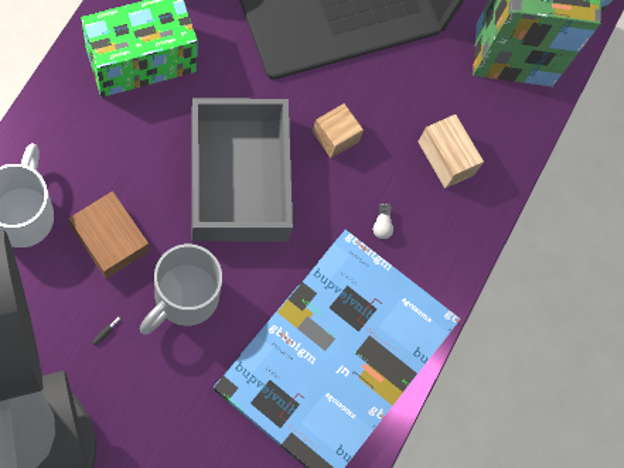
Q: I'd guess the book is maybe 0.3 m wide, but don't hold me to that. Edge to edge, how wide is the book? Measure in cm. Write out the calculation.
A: Distance from the camera ≈ 123.5 cm
Edges: (280, 308), (393, 402)
Span in pixels = √((393 − 280)² + (402 − 308)²) = 147 px
Focal length ≈ 1140 px
True span = distance from the camera × span in pixels ÷ focal length = 123.5 × 147 ÷ 1140 = 15.9 cm
